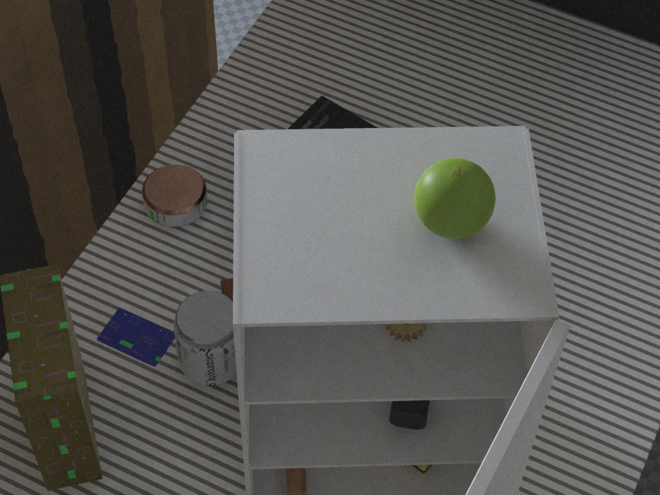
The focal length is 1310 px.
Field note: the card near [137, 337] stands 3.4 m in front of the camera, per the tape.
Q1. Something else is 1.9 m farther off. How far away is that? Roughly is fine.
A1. Going by the figure you gave, it's 5.3 m.

